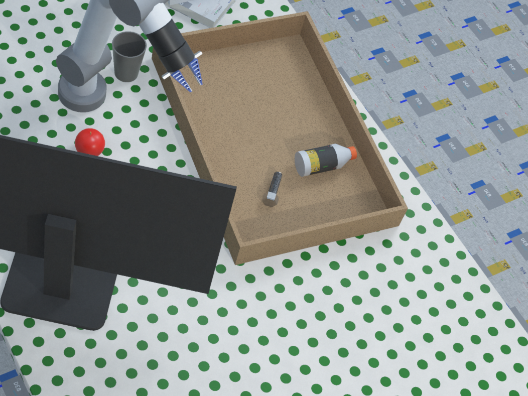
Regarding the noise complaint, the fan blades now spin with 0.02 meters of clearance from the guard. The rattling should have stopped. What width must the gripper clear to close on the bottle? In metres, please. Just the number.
0.06

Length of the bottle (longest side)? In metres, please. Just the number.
0.15

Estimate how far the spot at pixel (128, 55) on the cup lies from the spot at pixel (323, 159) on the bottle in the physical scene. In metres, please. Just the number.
0.53

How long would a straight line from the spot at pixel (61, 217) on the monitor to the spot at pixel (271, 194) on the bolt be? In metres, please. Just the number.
0.58

